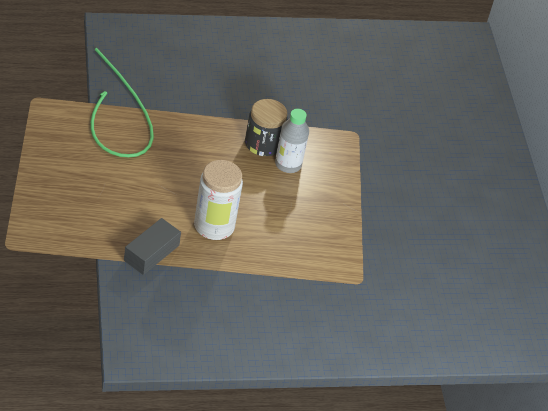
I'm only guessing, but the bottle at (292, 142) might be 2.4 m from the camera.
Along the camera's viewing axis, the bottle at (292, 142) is 2.9 m out.
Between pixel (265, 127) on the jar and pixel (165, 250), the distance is 0.3 m.
